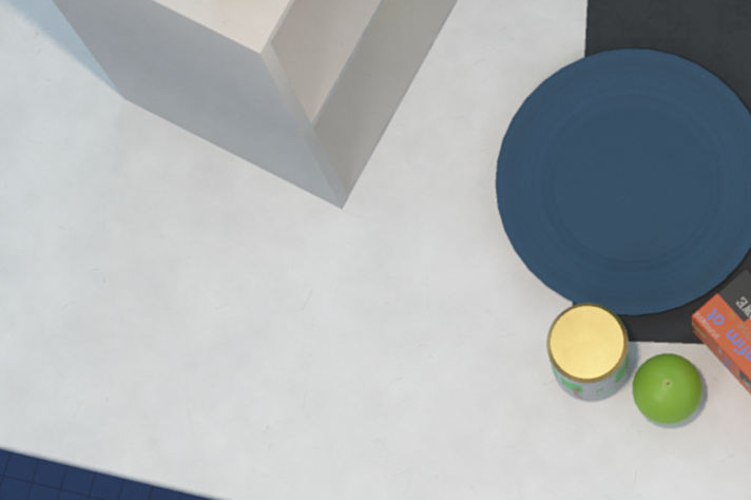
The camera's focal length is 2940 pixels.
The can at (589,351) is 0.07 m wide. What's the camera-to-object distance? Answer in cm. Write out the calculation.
Physical size ≈ 7.0 cm (from the question)
Edge pixels: (550, 359), (627, 344)
Size in pixels = √((627 - 550)² + (359 - 344)²) = 78 px
Depth = focal length · physical size / size in pixels = 2940 · 7.0 / 78 = 263.8 cm
